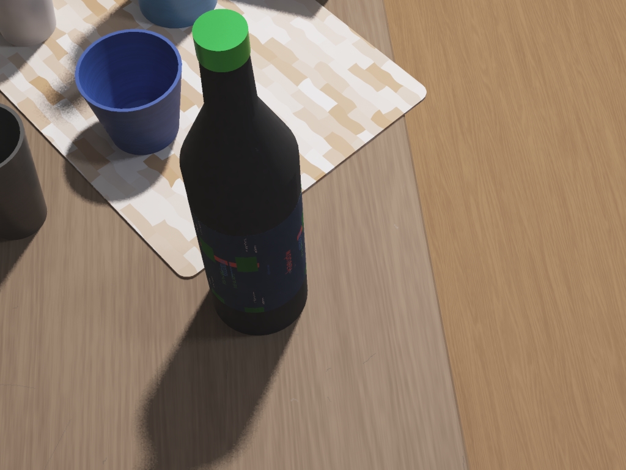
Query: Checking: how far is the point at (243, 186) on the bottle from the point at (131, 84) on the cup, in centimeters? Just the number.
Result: 30.8
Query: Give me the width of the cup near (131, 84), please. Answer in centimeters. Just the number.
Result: 8.3
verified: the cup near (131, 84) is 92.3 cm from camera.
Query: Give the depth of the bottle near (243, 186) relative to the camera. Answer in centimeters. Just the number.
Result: 63.8
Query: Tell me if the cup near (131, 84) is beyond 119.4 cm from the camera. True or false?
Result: false
